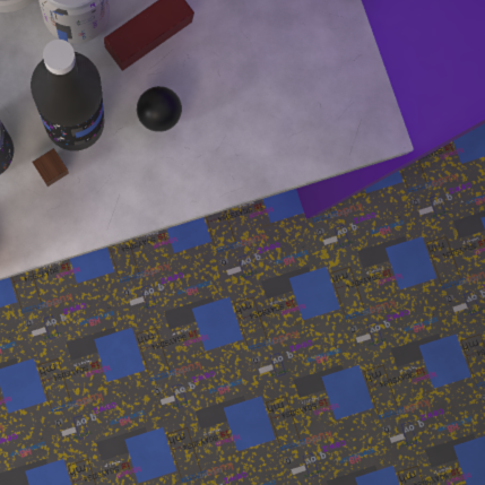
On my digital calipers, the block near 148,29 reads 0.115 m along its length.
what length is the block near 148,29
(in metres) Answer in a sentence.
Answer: The span of the block near 148,29 along its longest direction is 0.115 m.
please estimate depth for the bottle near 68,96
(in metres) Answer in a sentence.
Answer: The camera is separated from the bottle near 68,96 by 0.967 m.
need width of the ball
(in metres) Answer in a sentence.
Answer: The span of the ball from edge to edge is 0.054 m.
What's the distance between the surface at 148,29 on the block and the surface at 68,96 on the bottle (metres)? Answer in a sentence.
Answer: The straight-line distance between the surface at 148,29 on the block and the surface at 68,96 on the bottle is 0.237 m.
